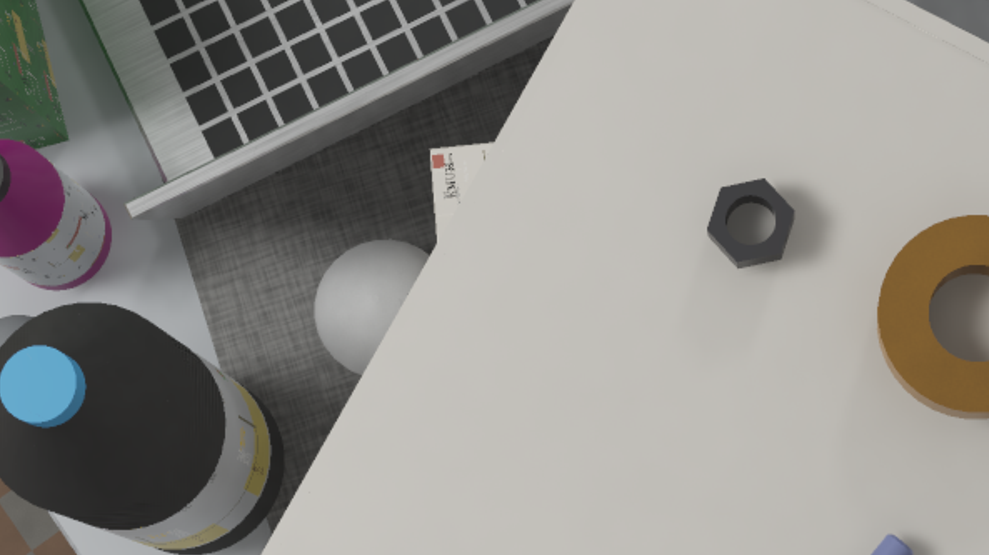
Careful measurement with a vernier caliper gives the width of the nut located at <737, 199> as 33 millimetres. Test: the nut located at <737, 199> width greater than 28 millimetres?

yes

